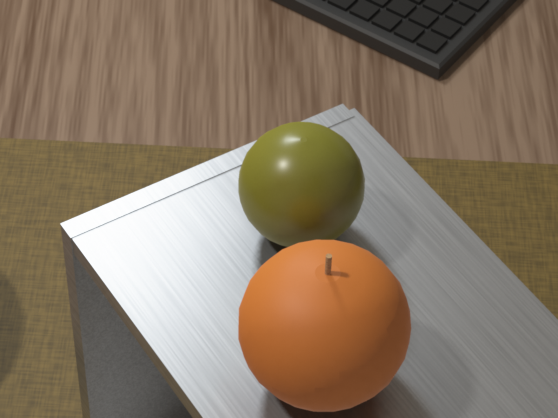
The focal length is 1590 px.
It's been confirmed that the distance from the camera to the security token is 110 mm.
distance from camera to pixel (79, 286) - 752 mm.
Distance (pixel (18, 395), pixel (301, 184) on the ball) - 310 mm.
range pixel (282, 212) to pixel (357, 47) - 469 mm.
